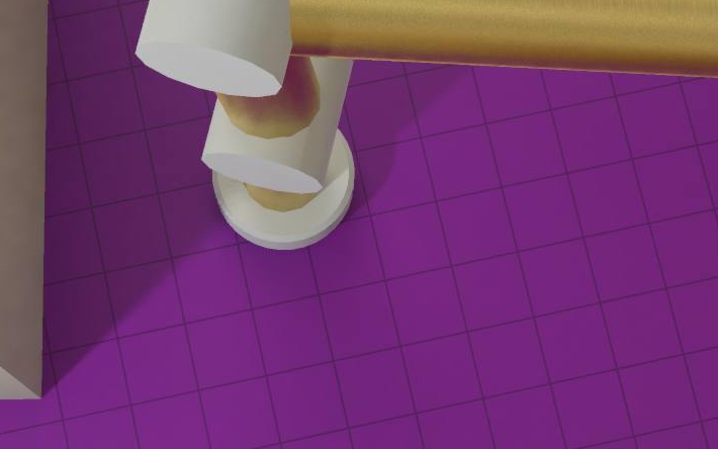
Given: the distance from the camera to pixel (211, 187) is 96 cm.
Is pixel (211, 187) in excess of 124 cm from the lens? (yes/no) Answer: No
